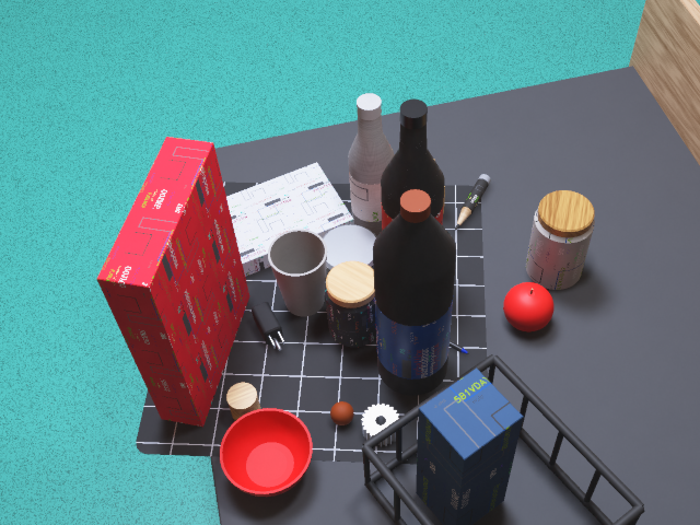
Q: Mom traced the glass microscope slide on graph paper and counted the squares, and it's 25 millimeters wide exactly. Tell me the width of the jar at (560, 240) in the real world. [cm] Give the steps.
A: Distance from the camera: about 110.6 cm
Edge pixels: (532, 233), (587, 247)
Size in the image = sqrt((587 - 532)^2 + (247 - 233)^2) = 57 px
Focal length: about 880 px
Physical size = distance from the camera * size in the image / focal length = 110.6 * 57 / 880 = 7.2 cm
